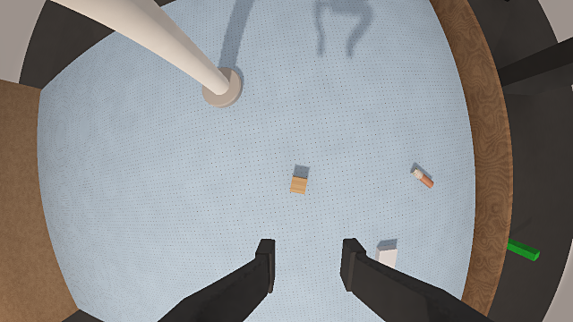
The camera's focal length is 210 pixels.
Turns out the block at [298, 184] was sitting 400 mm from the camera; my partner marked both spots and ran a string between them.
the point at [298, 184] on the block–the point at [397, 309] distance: 338 mm.
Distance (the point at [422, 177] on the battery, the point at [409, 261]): 212 mm.
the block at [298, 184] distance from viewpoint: 400 mm.
